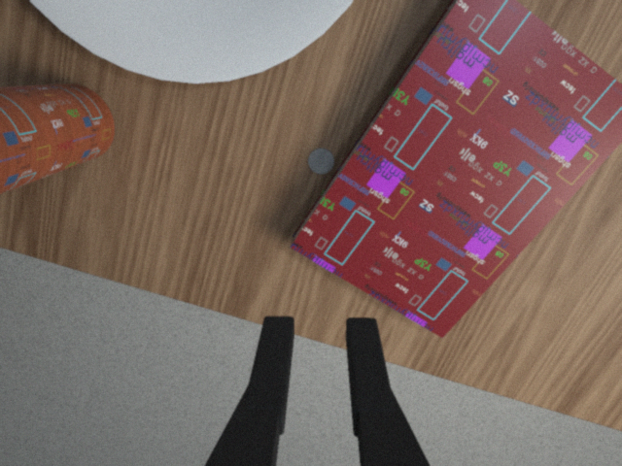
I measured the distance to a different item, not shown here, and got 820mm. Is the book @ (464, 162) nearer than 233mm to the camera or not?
No.
